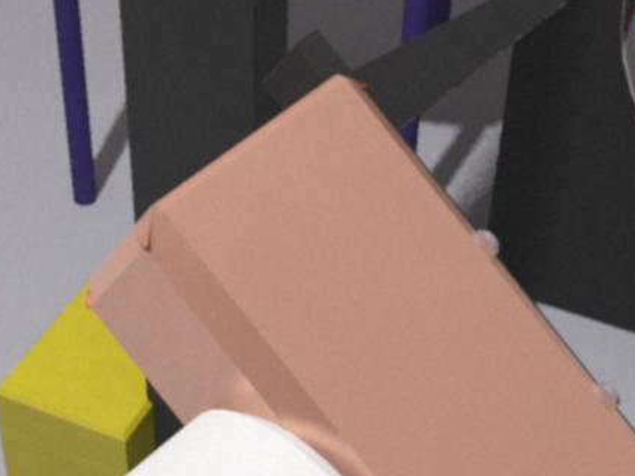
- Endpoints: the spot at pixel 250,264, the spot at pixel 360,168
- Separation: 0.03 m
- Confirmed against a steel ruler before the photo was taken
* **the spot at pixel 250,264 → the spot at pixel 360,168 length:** 0.03 m.
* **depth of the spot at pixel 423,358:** 0.27 m.
